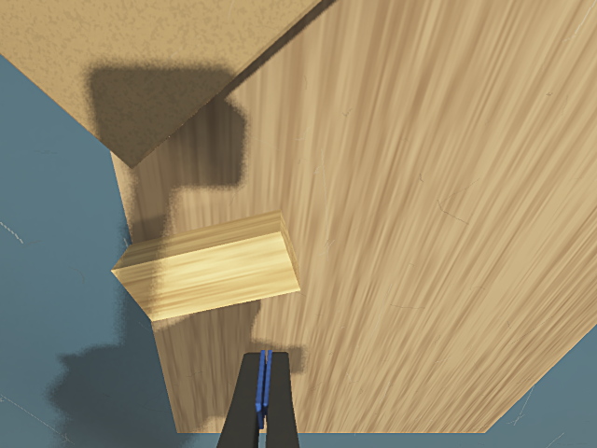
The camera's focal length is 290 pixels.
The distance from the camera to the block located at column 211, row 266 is 12 centimetres.
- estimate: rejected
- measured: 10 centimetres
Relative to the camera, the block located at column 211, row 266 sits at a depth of 10 centimetres.
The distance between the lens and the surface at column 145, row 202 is 10 centimetres.
